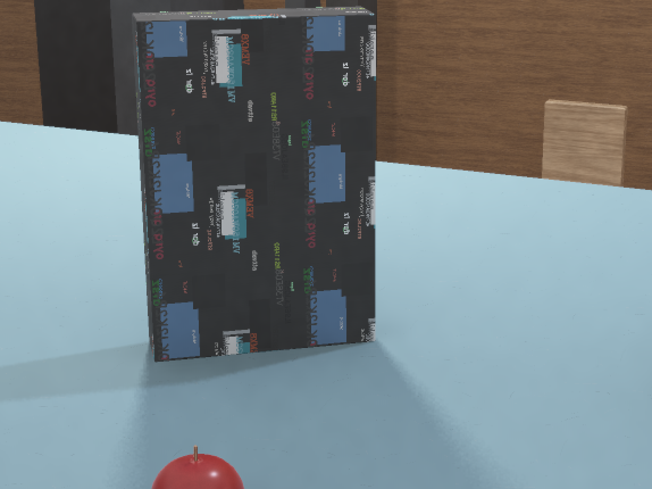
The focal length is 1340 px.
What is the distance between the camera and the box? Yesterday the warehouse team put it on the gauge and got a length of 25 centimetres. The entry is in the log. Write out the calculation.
Actual size = 25.0 cm (as stated)
Endpoints: (253, 9), (264, 350)
Apparent size = √((264 - 253)² + (350 - 9)²) = 341 px
Distance from the camera = focal length × actual size / apparent size = 1340 × 25.0 / 341 = 98.2 cm
